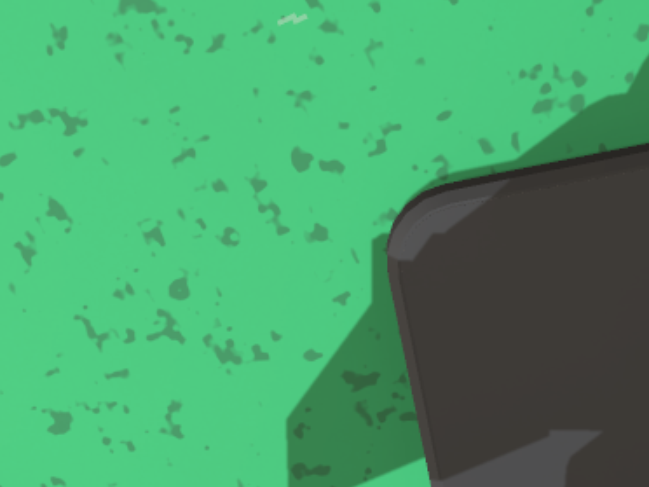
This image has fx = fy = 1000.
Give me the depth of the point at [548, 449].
5.9 in

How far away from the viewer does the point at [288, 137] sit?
5.8 in

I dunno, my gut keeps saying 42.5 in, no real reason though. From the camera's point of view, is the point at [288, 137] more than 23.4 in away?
no

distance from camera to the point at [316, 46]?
5.7 in

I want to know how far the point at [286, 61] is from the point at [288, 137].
0.4 in

